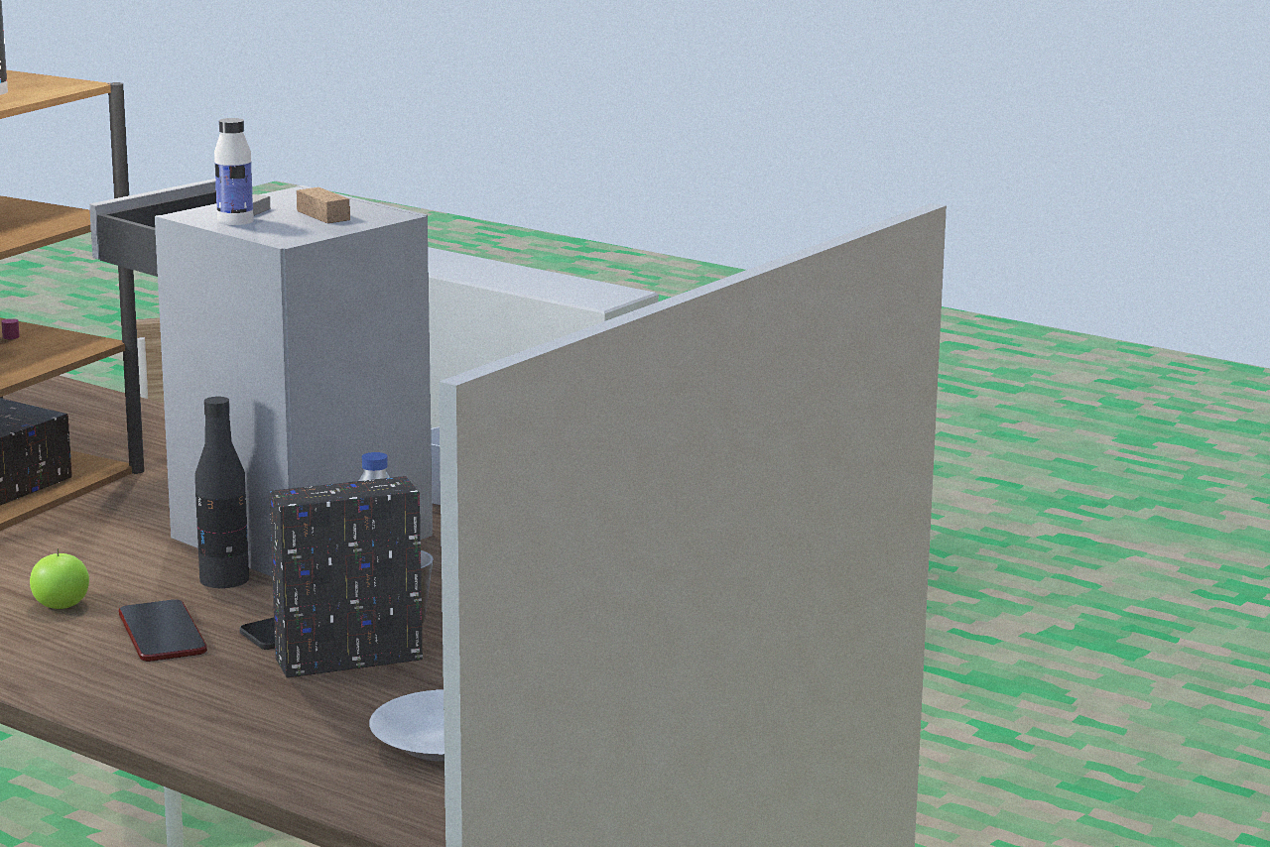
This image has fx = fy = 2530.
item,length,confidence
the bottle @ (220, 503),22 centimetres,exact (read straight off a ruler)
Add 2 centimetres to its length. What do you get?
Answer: 24 centimetres.
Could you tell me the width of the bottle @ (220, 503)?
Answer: ~5 centimetres.
